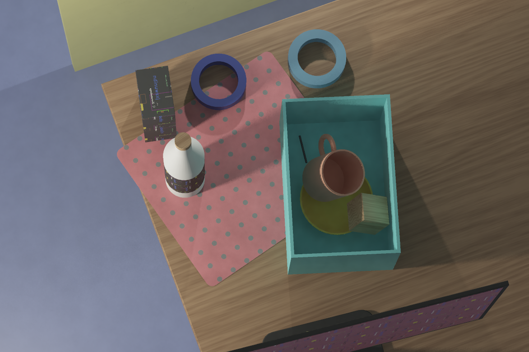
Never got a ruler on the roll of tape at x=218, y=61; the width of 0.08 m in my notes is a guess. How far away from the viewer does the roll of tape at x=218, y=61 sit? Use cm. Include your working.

Real span: about 10.6 cm
Edges: (191, 81), (246, 81)
Apparent span = 246 - 191 = 55 px
Focal length: about 2060 px
Distance from the camera = focal length * real span / apparent span = 2060 * 10.6 / 55 = 397.0 cm
